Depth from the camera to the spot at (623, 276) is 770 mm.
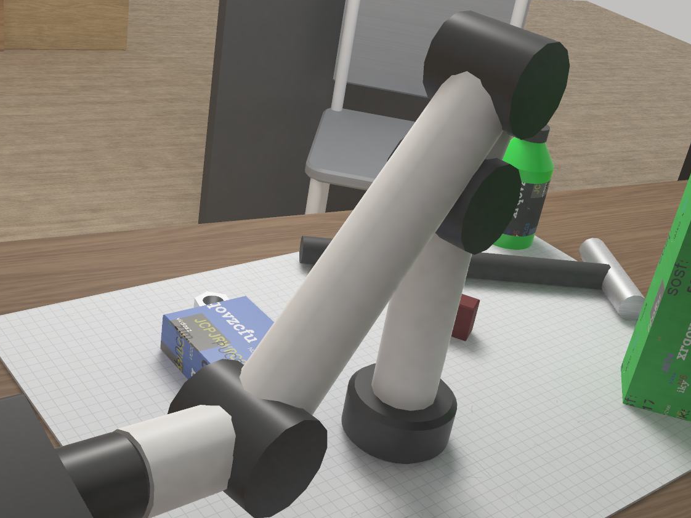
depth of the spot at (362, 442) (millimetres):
552
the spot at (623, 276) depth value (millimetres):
770
